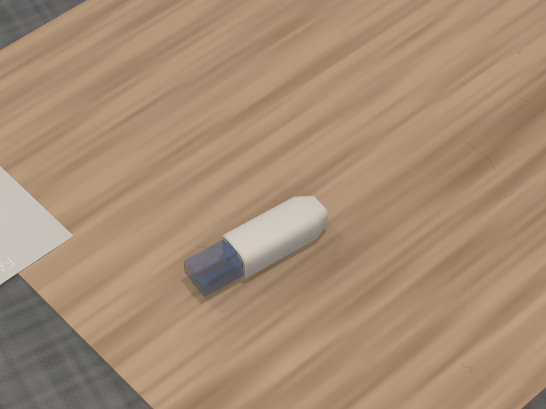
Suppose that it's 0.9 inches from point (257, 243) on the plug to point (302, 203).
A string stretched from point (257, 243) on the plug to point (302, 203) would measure 0.9 inches.
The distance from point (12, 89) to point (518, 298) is 8 inches.
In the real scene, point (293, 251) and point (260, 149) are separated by 1.9 inches, point to point.
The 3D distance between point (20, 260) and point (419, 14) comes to 7.4 inches.
